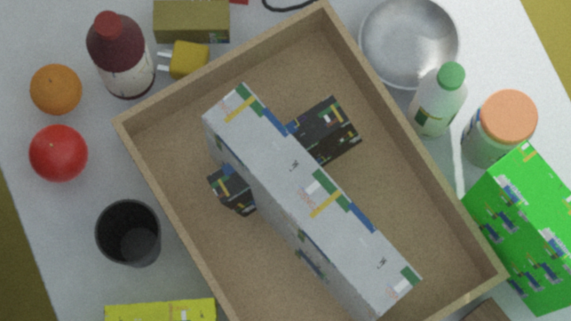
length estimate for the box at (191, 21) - 9 centimeters
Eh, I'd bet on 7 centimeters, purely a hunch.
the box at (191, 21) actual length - 9 centimeters
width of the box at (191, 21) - 5 centimeters
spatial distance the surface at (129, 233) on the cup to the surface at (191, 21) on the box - 27 centimeters
